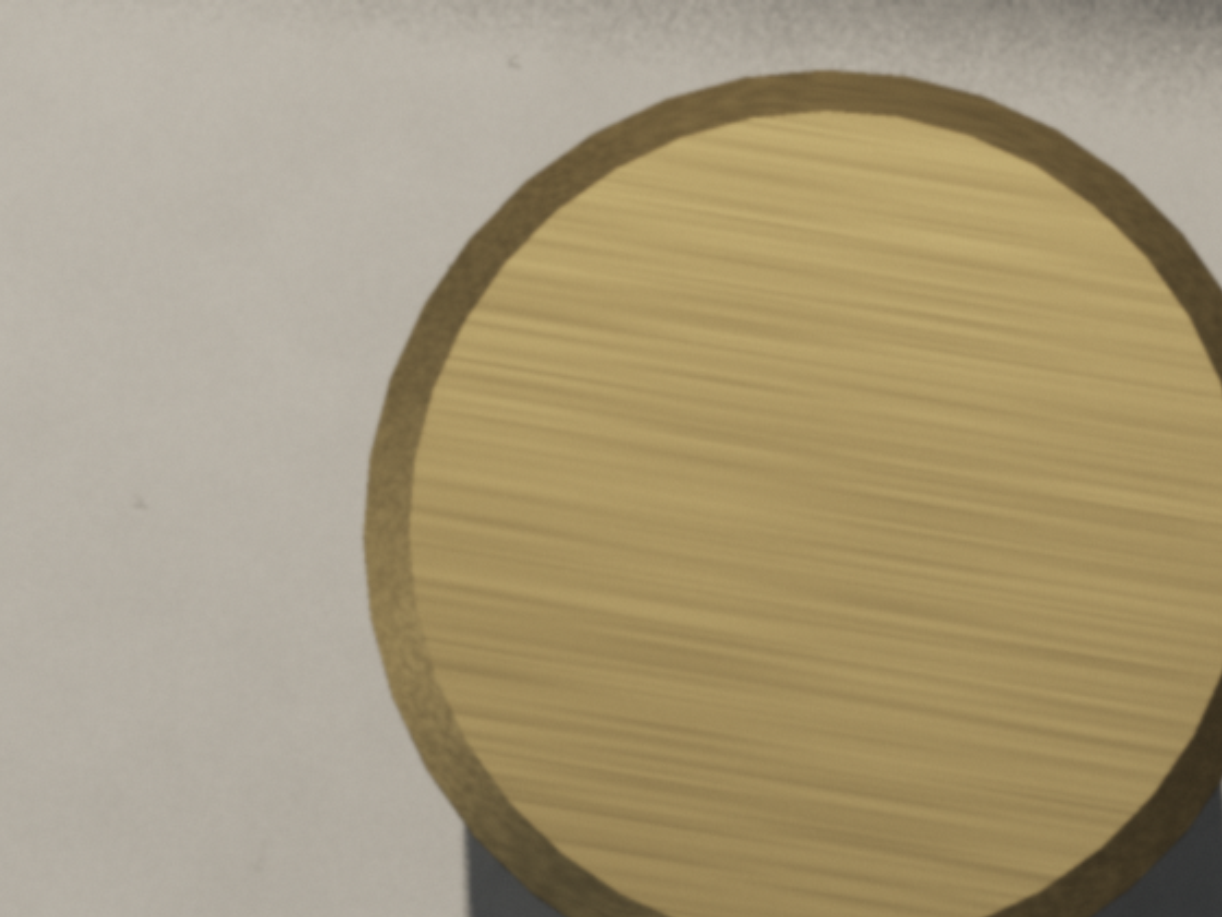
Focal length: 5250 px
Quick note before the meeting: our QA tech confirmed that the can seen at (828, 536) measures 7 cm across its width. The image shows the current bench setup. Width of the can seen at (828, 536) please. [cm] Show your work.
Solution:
Actual span: about 7.0 cm (your figure)
No estimate is needed, so the answer is 7.0 cm.
